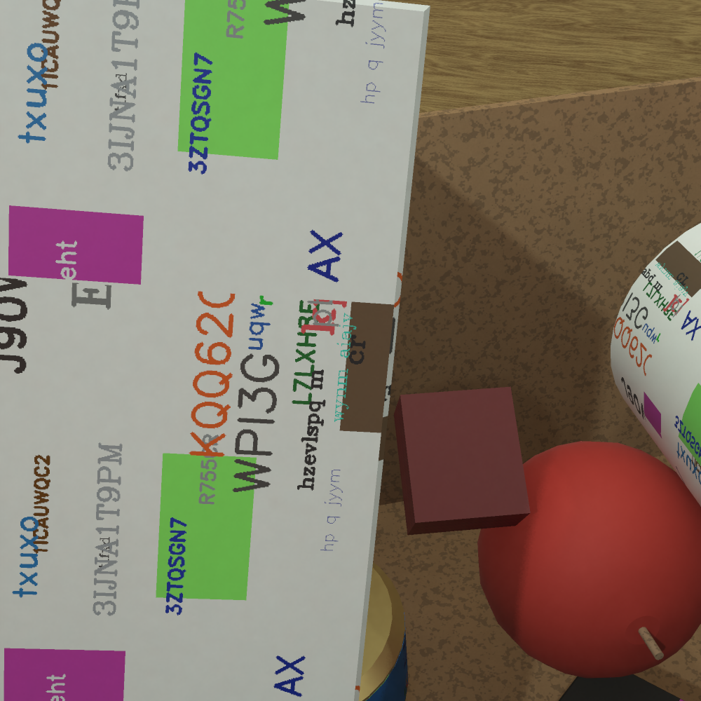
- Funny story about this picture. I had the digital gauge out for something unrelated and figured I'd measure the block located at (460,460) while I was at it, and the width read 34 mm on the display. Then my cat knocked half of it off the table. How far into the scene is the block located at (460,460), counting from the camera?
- 277 mm
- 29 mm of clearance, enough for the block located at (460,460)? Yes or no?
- no
